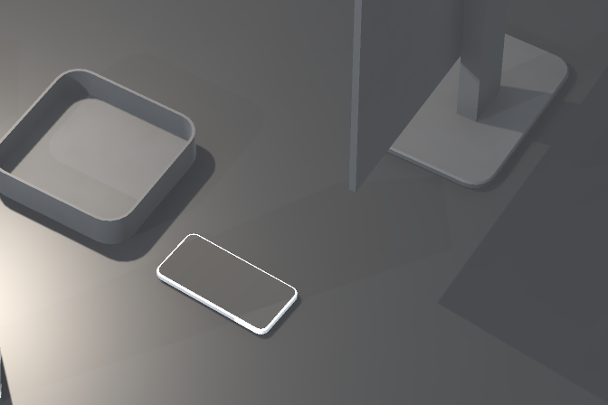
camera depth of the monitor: 3.02 m
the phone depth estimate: 3.01 m
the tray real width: 0.19 m
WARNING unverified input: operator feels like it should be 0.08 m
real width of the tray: 0.19 m
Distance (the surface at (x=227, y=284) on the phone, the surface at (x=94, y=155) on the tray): 0.24 m
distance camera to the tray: 3.13 m
